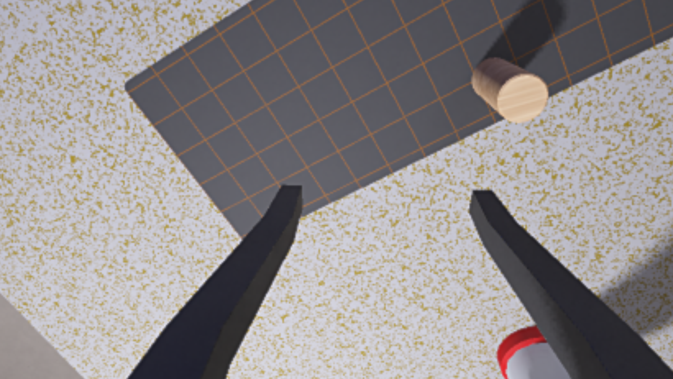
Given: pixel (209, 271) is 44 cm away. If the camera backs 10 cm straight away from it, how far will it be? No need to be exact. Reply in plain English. That comes to 54 cm.
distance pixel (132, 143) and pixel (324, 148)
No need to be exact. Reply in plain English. A straight line from pixel (132, 143) to pixel (324, 148) would be 18 cm long.
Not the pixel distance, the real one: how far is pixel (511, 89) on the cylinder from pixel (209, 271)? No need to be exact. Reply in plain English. Between pixel (511, 89) on the cylinder and pixel (209, 271), the distance is 35 cm.
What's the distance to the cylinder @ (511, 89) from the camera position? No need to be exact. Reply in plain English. The distance from the camera to the cylinder @ (511, 89) is 25 cm.
